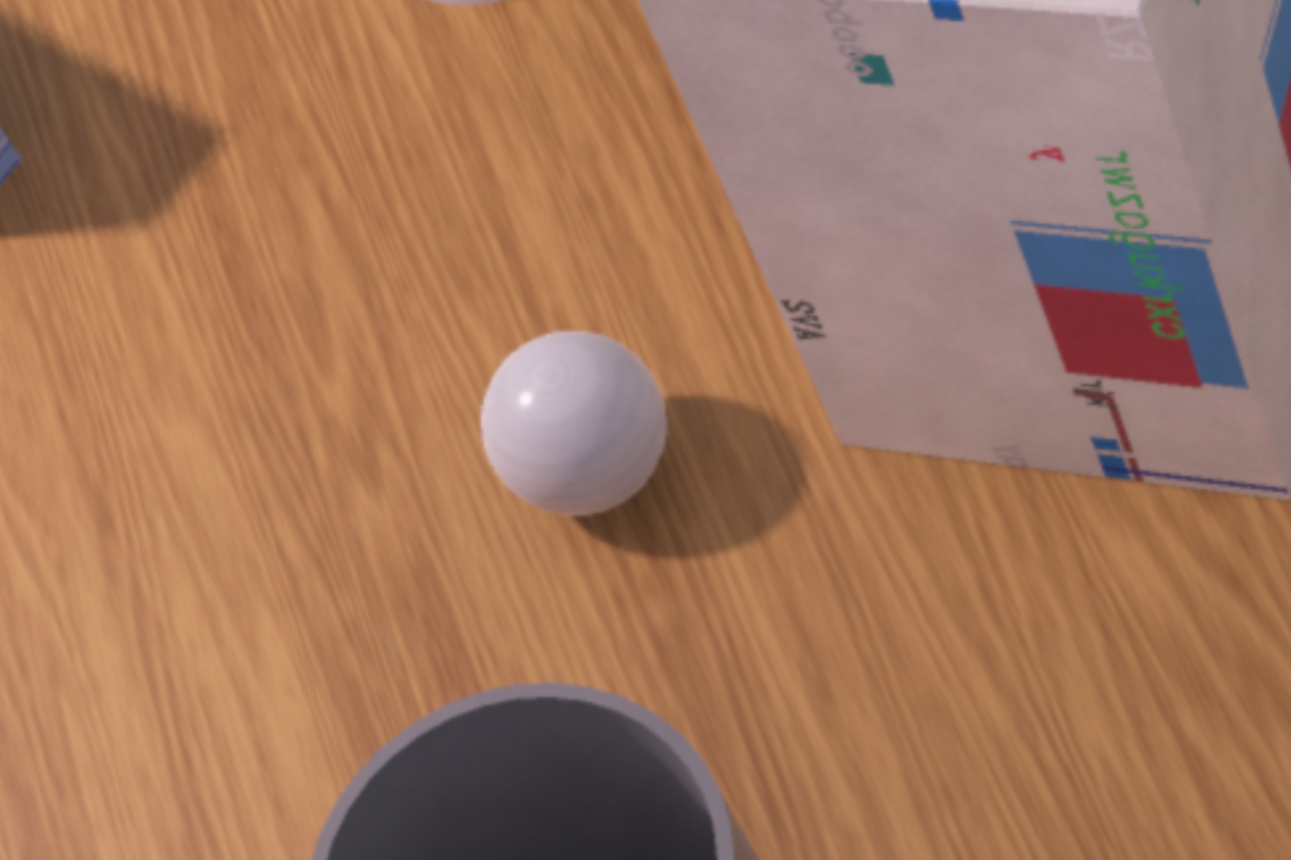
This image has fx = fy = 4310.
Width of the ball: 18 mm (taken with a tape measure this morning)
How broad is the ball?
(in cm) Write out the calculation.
Real size ≈ 1.8 cm (your figure)
There's nothing to calculate: the width is 1.8 cm.
